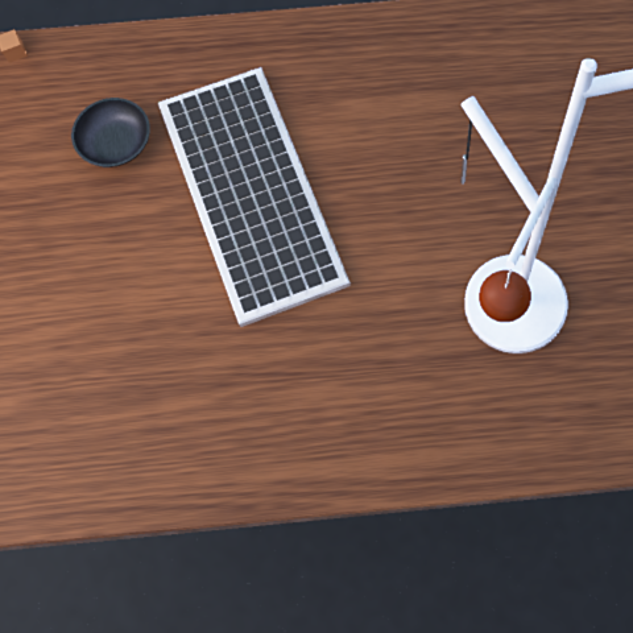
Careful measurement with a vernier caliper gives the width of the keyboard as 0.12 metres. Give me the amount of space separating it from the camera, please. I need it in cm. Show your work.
Physical size ~ 12.0 cm (given)
Opposite edges: (200, 214), (305, 175)
Apparent size = sqrt((305 - 200)**2 + (214 - 175)**2) = 112 px
Focal length ~ 940 px
Depth = focal length * physical size / apparent size = 940 * 12.0 / 112 = 100.7 cm
